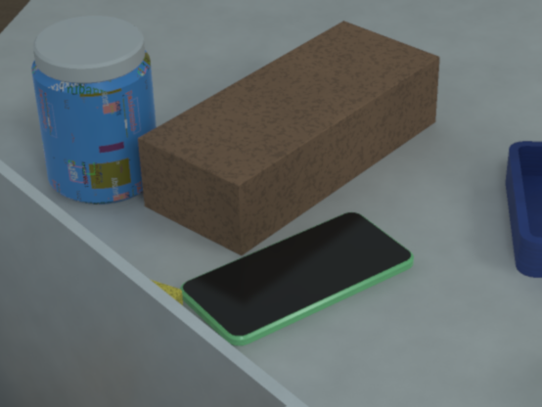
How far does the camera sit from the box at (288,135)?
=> 96.6 cm
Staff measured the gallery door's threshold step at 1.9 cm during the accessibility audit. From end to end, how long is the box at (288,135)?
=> 25.7 cm
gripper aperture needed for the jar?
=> 8.4 cm
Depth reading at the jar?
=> 94.7 cm
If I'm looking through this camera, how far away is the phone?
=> 92.2 cm
